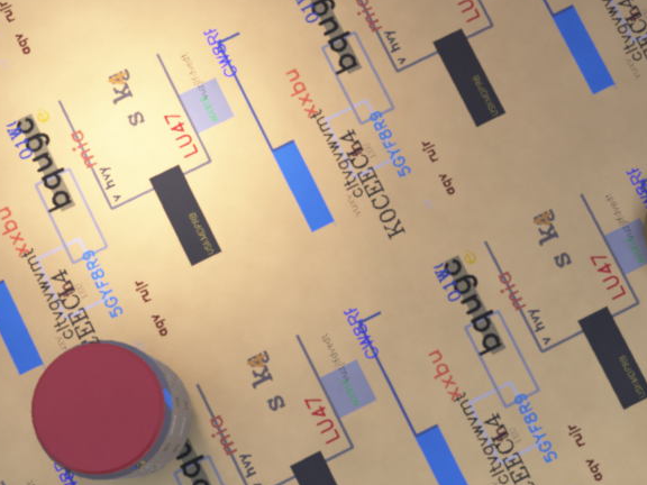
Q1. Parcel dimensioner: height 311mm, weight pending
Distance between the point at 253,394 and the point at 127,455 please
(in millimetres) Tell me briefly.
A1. Looks like 165mm.

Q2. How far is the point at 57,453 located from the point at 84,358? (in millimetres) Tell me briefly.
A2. About 59mm.

